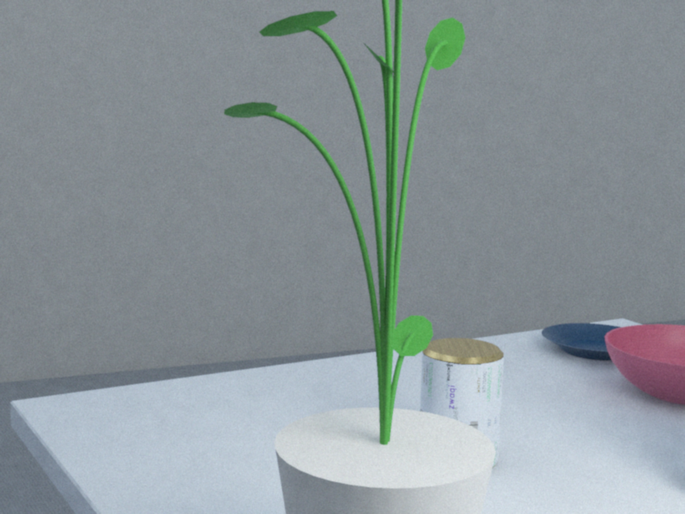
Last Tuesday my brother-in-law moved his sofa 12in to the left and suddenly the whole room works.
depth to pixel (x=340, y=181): 24.6in
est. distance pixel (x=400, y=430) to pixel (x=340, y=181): 6.9in
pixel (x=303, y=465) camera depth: 24.4in
